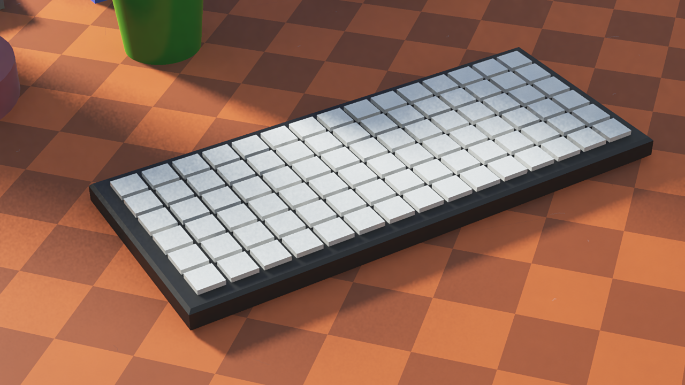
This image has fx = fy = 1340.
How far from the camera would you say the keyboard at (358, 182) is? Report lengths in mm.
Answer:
746 mm
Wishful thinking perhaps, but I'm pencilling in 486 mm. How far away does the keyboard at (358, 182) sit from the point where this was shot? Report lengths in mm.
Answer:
746 mm
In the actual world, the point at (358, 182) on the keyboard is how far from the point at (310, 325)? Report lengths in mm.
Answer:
106 mm
